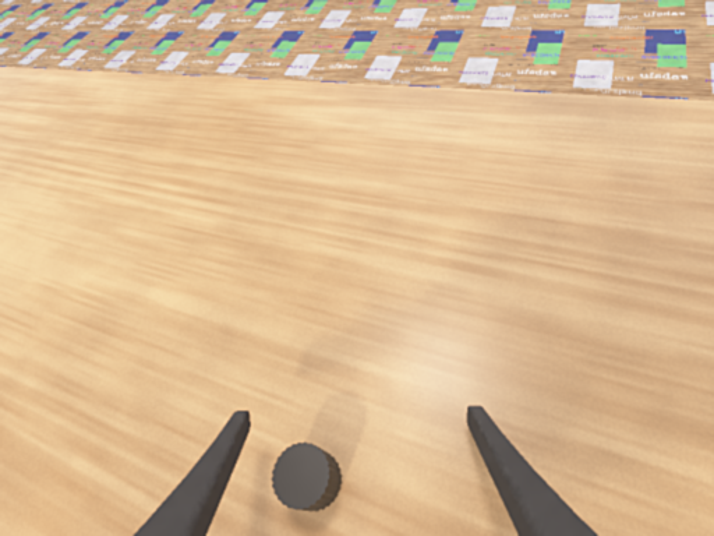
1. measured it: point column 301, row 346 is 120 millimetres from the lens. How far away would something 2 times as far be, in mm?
240 millimetres
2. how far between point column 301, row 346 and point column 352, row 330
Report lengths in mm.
16 millimetres
